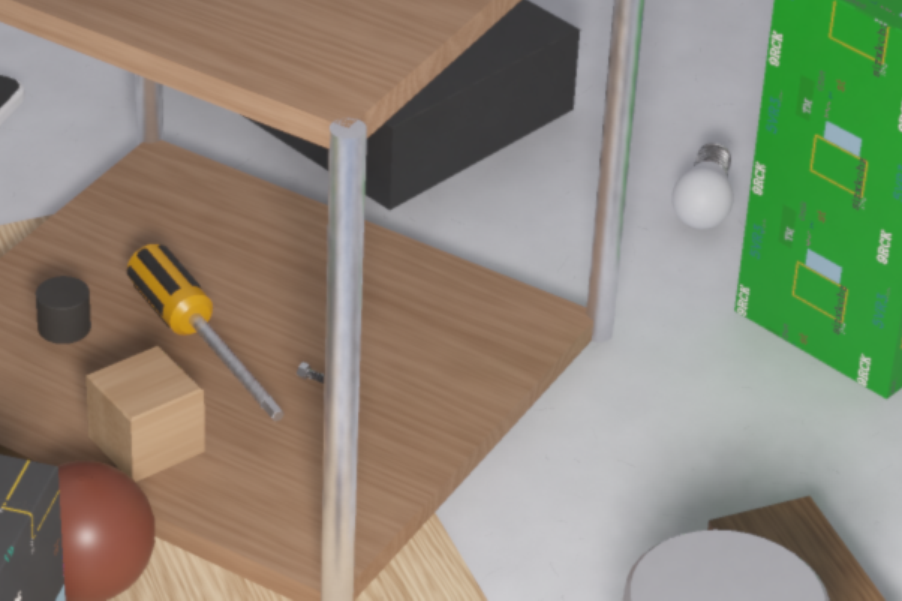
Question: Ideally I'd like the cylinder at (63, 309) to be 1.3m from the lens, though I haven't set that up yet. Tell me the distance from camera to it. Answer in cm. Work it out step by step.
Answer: Physical size ≈ 2.3 cm
Edges: (36, 310), (89, 310)
Apparent size = 89 − 36 = 53 px
Focal length ≈ 2910 px
Depth = focal length × physical size / apparent size = 2910 × 2.3 / 53 = 126.3 cm
